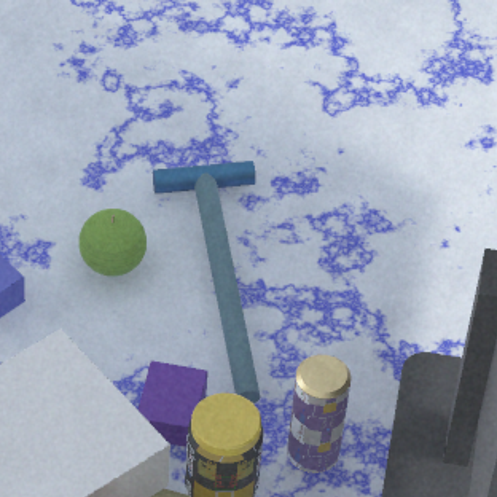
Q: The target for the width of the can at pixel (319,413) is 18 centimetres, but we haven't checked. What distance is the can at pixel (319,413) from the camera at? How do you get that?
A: True size ~ 5.2 cm
Edge pixels: (291, 410), (345, 416)
Apparent size = sqrt((345 - 291)**2 + (416 - 410)**2) = 54 px
Focal length ~ 2360 px
Depth = focal length * true size / apparent size = 2360 * 5.2 / 54 = 227.3 cm
